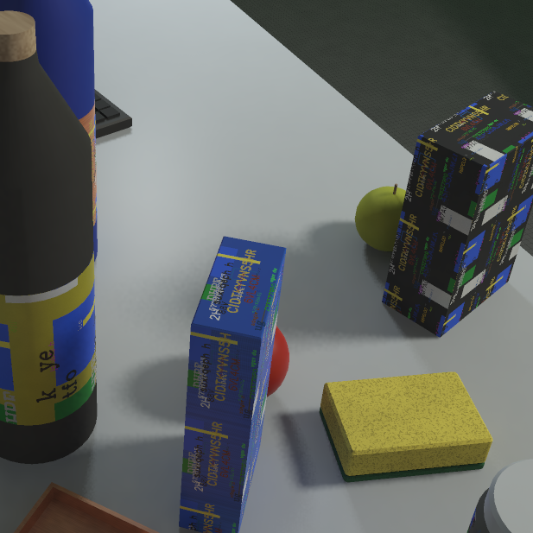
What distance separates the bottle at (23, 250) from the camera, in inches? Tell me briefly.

21 inches.

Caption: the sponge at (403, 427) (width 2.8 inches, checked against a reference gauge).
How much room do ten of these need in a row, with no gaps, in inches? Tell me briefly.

That would be 28 inches.

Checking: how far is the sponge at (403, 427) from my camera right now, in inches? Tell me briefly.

Depth: 25.3 inches.

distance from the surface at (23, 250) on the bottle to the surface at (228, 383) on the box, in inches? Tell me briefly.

It comes to 5.5 inches.

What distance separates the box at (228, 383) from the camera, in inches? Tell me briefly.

The depth is 20.5 inches.

